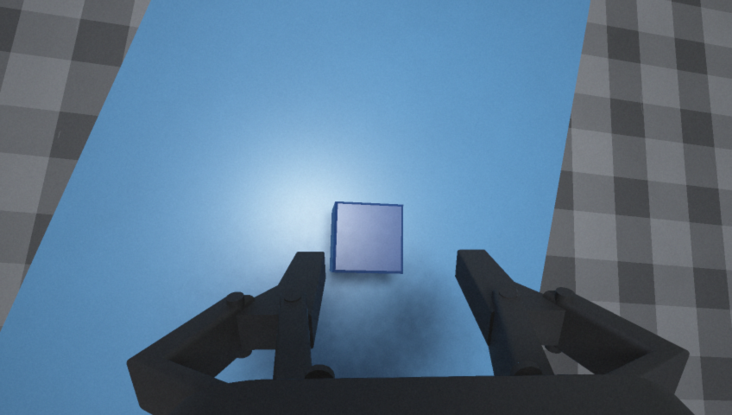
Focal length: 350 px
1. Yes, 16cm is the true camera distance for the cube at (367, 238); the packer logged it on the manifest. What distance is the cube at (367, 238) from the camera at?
16cm
